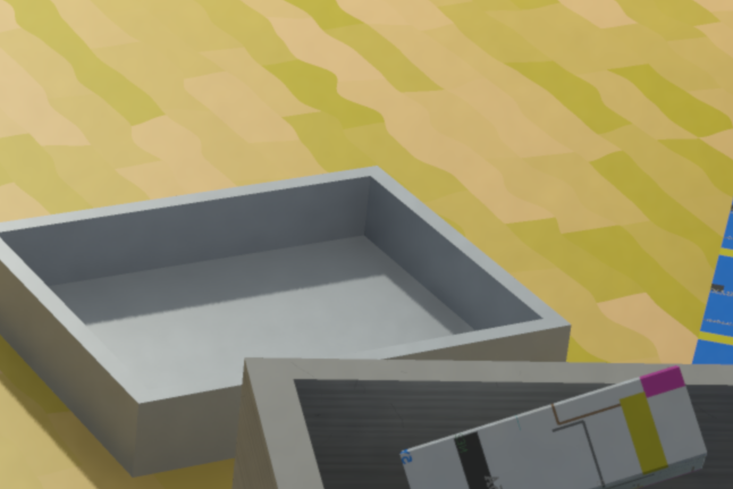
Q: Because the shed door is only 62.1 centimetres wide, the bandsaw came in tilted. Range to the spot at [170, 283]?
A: 128.4 centimetres
